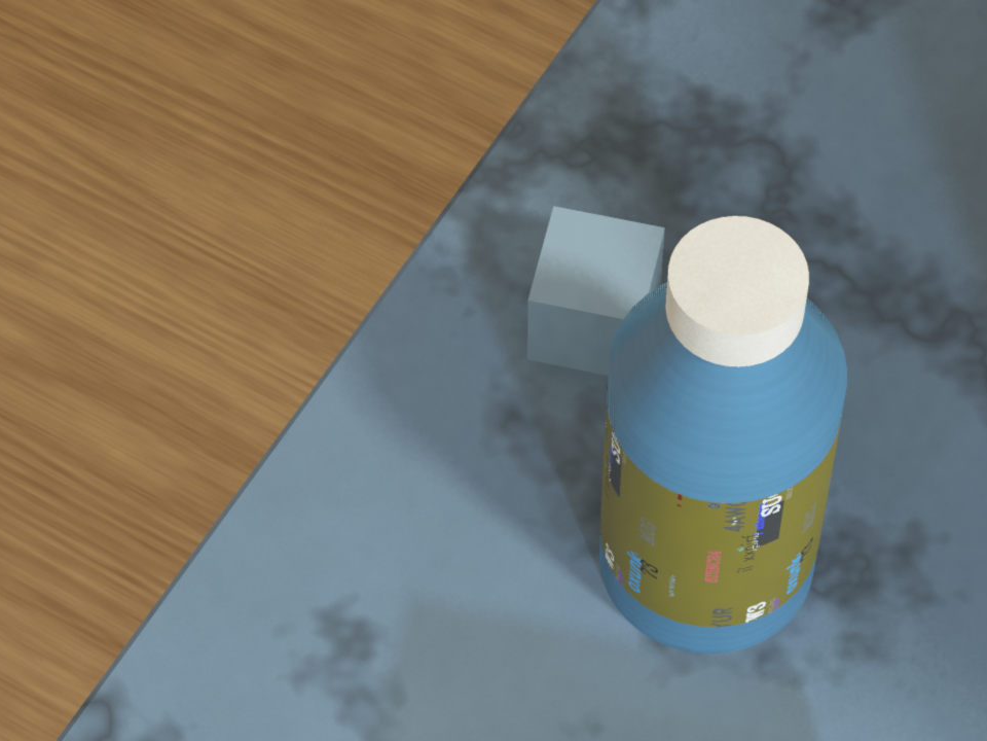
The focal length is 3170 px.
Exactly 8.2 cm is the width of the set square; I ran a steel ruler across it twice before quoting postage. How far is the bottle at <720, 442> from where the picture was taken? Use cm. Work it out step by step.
Physical span ~ 5.2 cm
Edges: (605, 427), (836, 442)
Span in the image = sqrt((836 - 605)**2 + (442 - 427)**2) = 231 px
Distance = focal length * physical span / span in the image = 3170 * 5.2 / 231 = 71.4 cm
